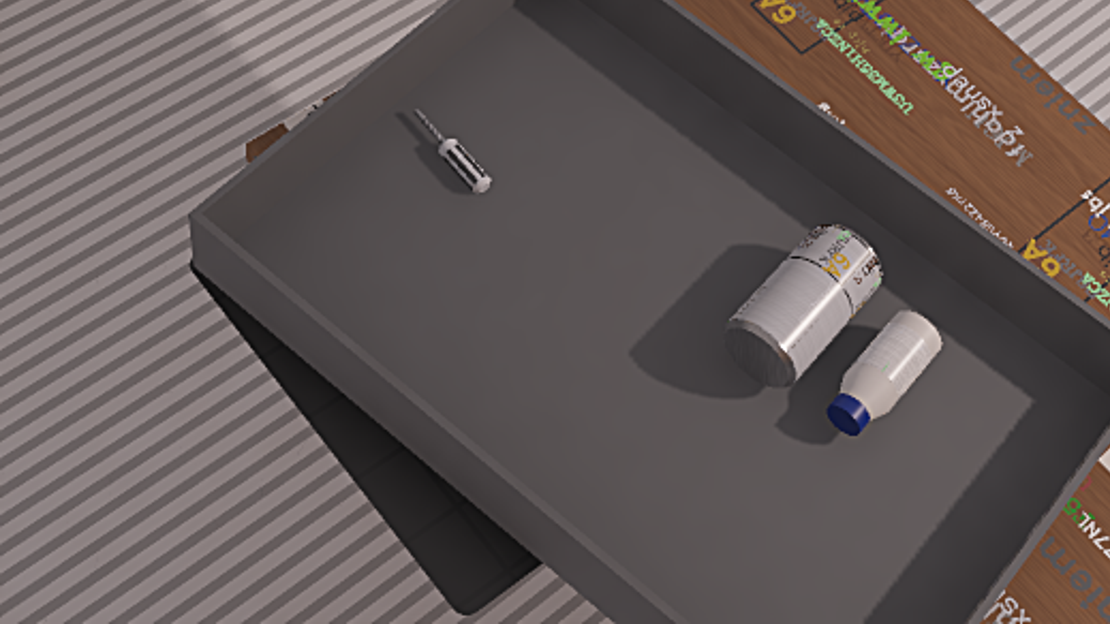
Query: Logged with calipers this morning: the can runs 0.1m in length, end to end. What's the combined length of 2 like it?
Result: 0.2m
